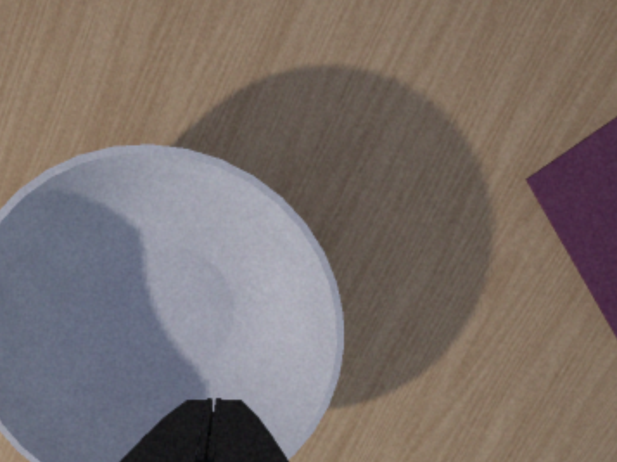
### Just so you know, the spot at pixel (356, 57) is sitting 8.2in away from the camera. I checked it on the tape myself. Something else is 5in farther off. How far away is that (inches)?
Going by the figure you gave, it's 13.2in.

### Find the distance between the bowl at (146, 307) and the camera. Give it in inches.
8.1in.

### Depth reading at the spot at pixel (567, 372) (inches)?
It's 9.2in away.

